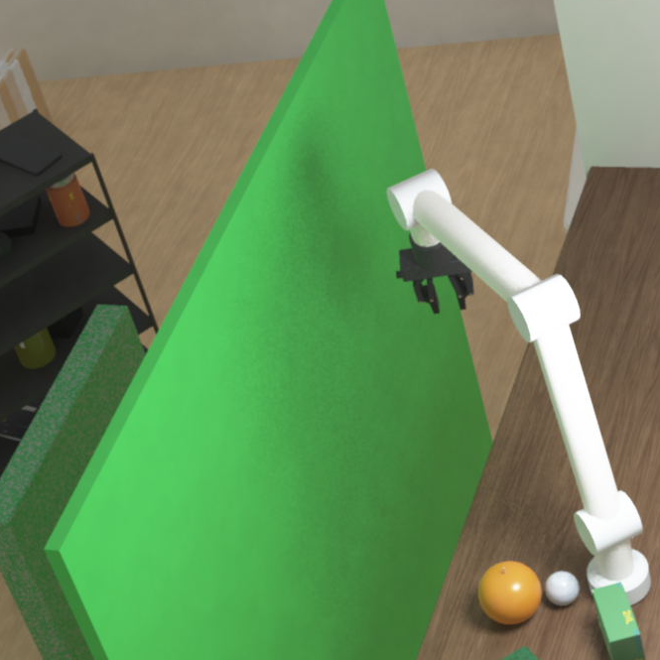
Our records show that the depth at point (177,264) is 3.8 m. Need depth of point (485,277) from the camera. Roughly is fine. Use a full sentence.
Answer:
The distance from the camera to point (485,277) is 2 m.
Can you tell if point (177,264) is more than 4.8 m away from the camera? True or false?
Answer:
false
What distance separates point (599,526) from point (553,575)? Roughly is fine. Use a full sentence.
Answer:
Taking depth into account, point (599,526) and point (553,575) are 0.1 m apart.
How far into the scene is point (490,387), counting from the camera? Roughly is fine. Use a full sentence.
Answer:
Measured from the camera, point (490,387) is 3.4 m away.
